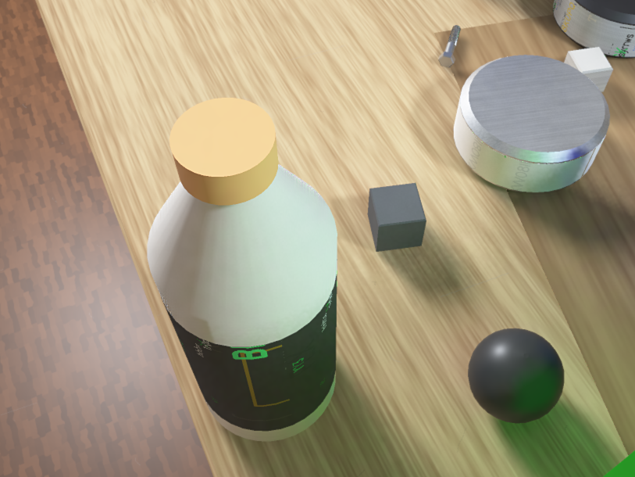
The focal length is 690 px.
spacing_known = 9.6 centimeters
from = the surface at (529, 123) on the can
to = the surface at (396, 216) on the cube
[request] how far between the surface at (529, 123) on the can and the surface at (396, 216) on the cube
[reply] 9.6 centimeters
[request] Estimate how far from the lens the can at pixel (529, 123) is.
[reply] 38.4 centimeters
